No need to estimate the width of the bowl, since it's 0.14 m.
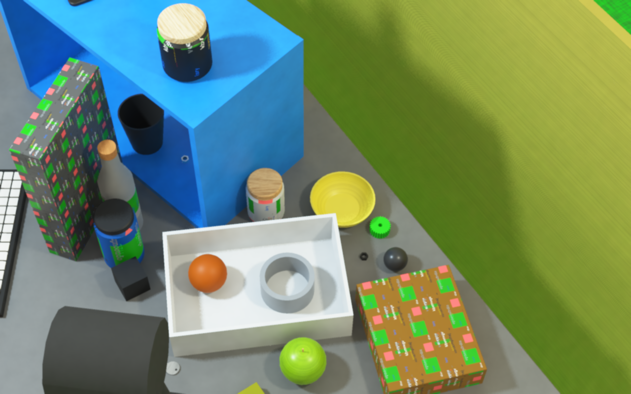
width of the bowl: 0.14 m
